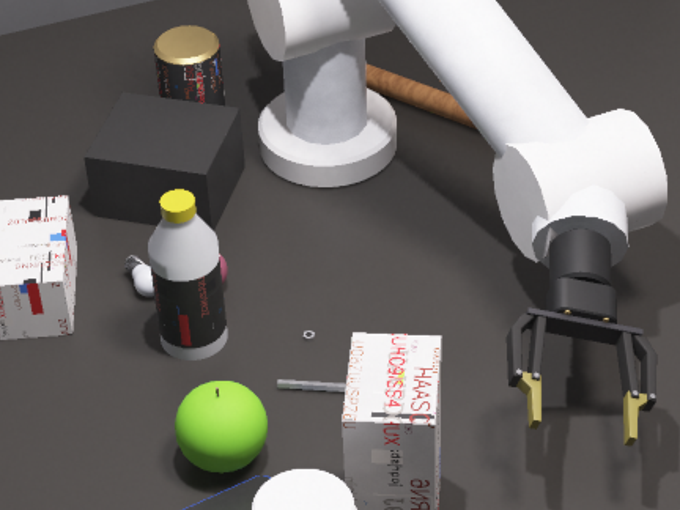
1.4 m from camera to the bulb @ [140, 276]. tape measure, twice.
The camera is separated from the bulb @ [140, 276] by 1.4 m.
